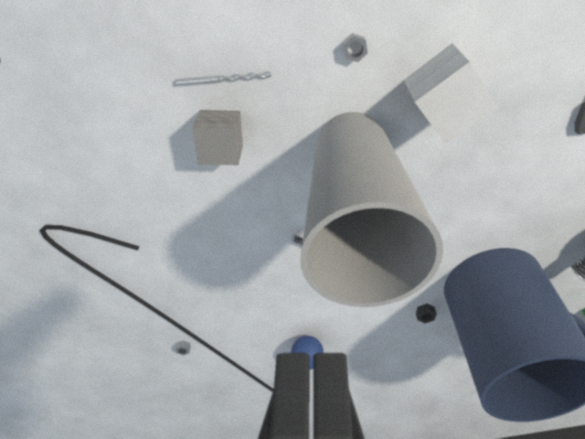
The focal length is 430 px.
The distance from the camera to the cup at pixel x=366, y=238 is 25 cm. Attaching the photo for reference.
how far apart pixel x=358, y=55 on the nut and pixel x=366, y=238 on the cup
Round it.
11 cm

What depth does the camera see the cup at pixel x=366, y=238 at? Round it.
25 cm

